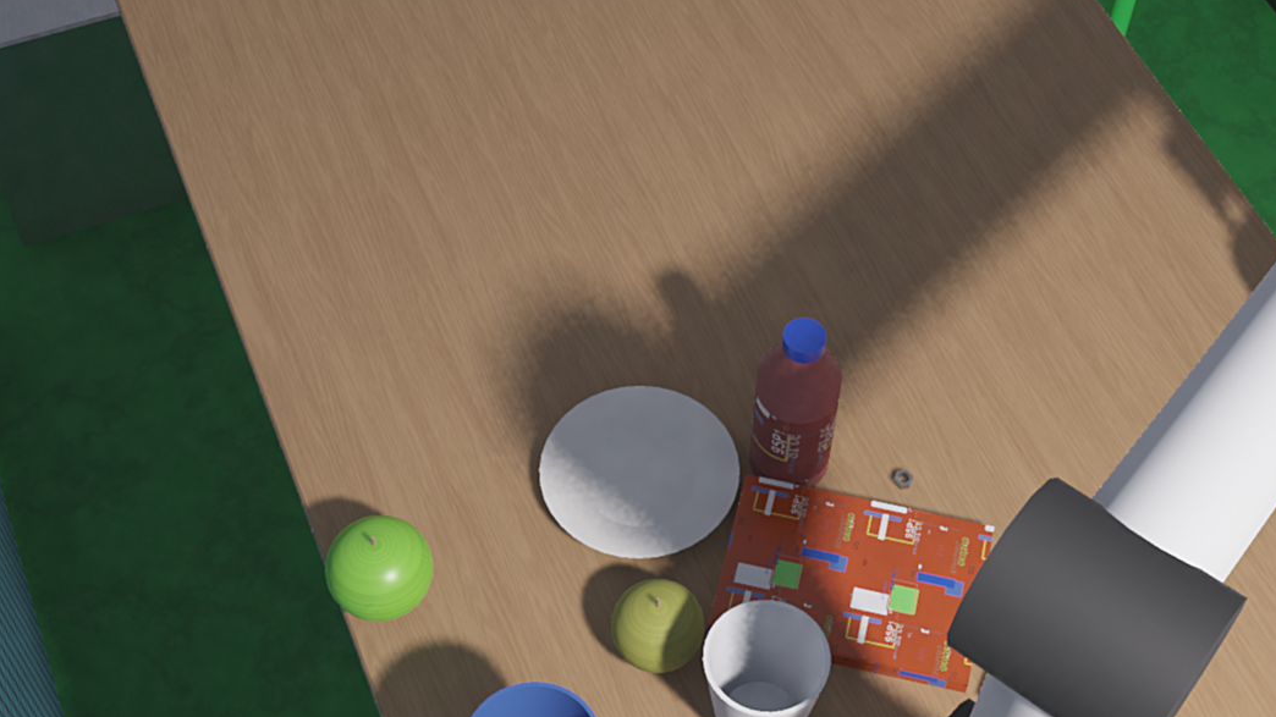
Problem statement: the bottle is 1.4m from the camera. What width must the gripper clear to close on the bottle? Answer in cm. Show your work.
Depth = 140.0 cm, as given
Opposite edges: (756, 394), (836, 406)
Size in the image = sqrt((836 - 756)^2 + (406 - 394)^2) = 81 px
Focal length ≈ 1950 px
Real size = depth * size in the image / focal length = 140.0 * 81 / 1950 = 5.8 cm
